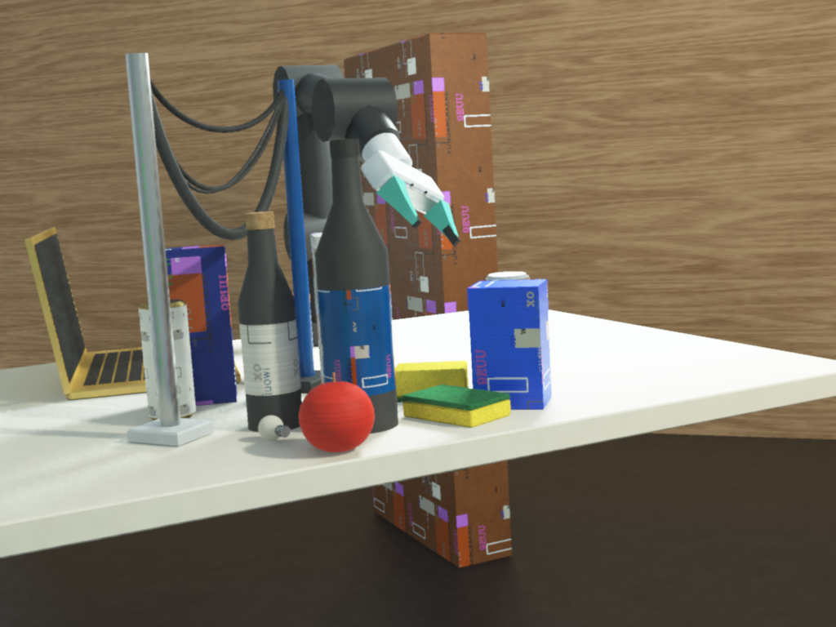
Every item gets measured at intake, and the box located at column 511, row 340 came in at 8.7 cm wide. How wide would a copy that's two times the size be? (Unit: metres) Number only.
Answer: 0.174
